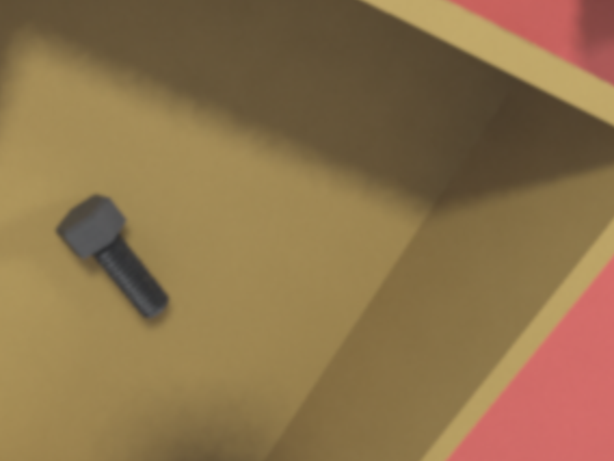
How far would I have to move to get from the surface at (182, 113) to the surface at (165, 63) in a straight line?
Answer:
1.3 cm
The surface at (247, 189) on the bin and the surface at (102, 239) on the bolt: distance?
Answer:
4.2 cm
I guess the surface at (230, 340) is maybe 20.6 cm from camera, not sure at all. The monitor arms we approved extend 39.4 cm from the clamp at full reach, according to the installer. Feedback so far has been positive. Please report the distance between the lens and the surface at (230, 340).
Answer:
22.5 cm
